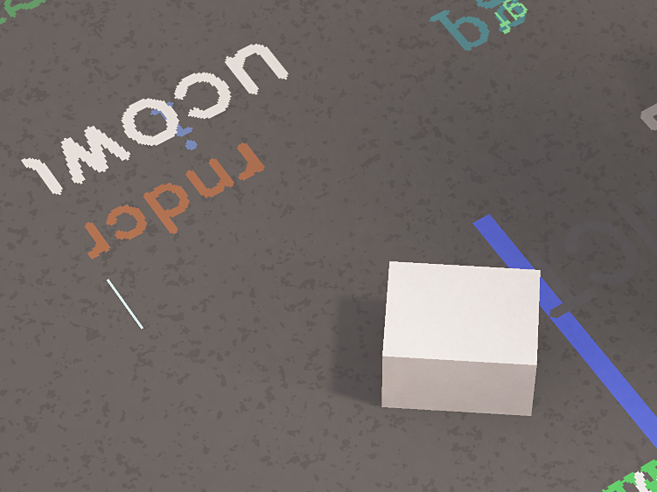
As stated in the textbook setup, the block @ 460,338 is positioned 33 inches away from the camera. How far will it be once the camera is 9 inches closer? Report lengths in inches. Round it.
24 inches.
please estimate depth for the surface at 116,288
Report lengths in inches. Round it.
35 inches.
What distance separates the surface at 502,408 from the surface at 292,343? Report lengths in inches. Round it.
3 inches.
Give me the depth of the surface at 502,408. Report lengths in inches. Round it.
34 inches.
